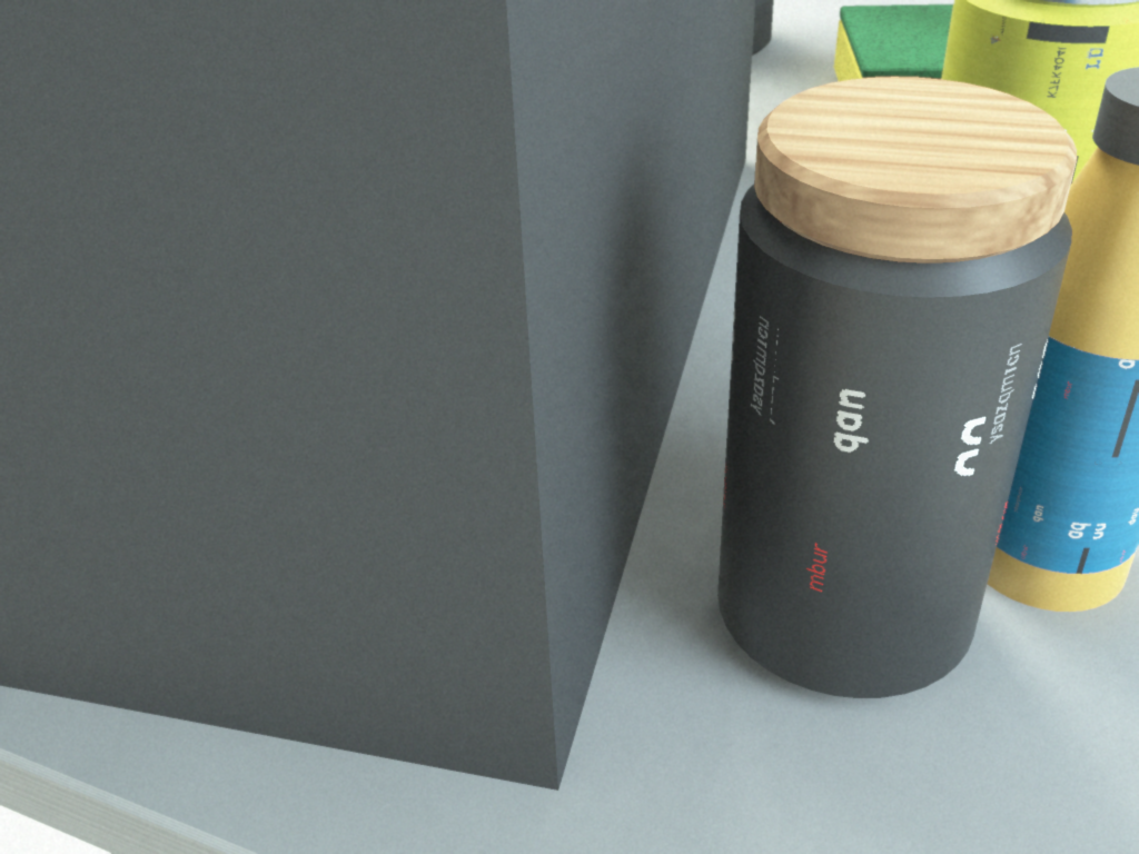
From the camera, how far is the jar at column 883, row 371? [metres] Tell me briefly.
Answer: Approximately 0.245 metres.
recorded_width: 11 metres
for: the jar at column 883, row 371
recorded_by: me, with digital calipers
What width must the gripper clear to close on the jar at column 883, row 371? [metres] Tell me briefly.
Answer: Roughly 0.068 metres. The 11 metres figure must have the wrong number or unit.
